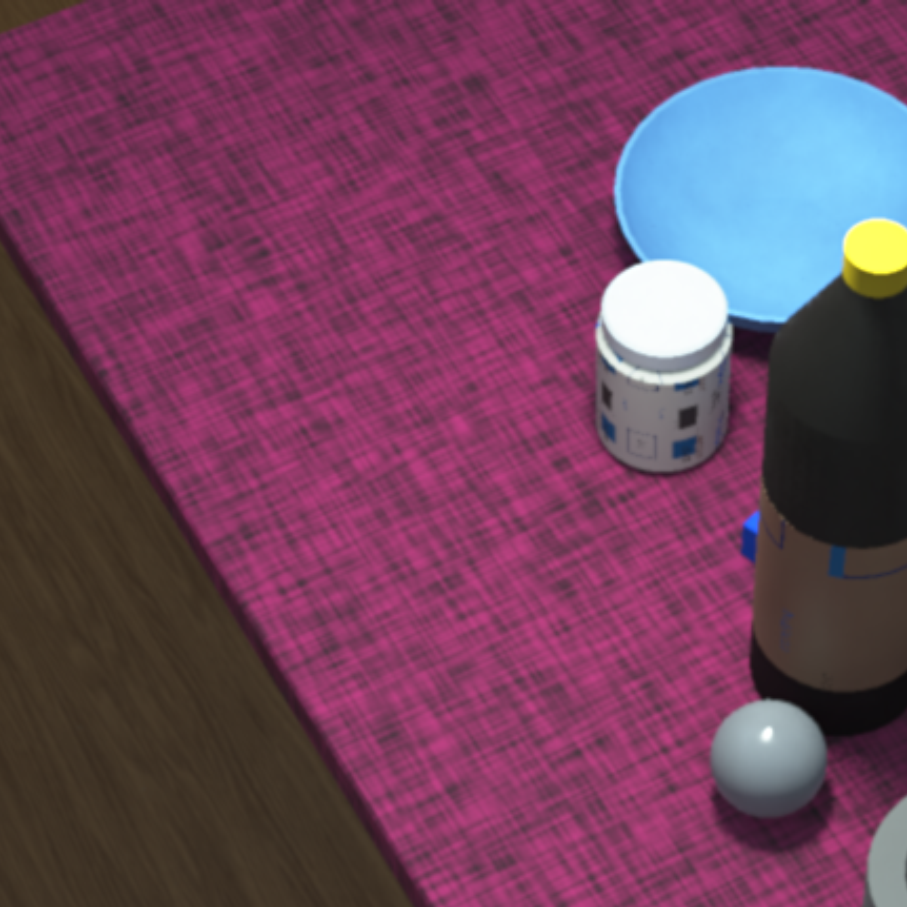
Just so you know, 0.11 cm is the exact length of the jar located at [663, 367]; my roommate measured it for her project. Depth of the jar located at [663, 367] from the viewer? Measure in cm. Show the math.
0.11 cm can't be right, so I'll go by the picture.
Physical span ≈ 10.9 cm
Endpoints: (663, 261), (663, 470)
Span in the image = 470 - 261 = 209 px
Focal length ≈ 3390 px
Depth = focal length · physical span / span in the image = 3390 · 10.9 / 209 = 176.8 cm
